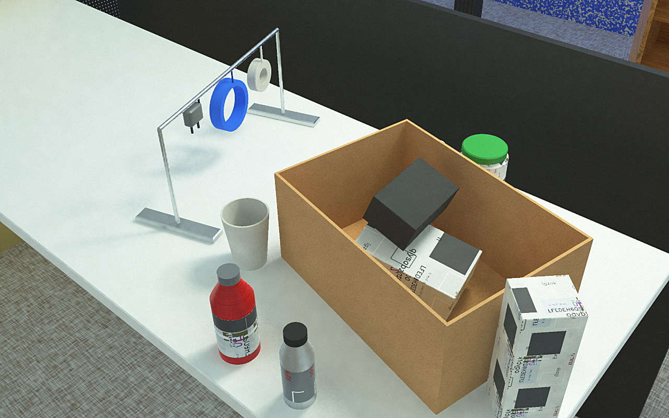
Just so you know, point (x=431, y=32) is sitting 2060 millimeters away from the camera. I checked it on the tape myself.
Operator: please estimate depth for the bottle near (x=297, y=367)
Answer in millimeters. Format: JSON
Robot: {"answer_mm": 1140}
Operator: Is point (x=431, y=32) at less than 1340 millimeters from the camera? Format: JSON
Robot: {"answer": false}
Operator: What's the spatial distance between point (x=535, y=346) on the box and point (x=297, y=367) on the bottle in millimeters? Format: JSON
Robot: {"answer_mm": 379}
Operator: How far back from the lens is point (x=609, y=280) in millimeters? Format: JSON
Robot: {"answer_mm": 1448}
